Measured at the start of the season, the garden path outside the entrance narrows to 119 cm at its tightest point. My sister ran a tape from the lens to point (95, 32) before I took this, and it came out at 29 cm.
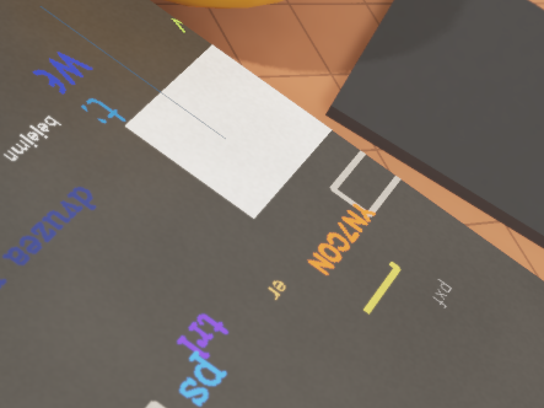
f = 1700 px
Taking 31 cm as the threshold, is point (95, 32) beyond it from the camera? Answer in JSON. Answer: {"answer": false}
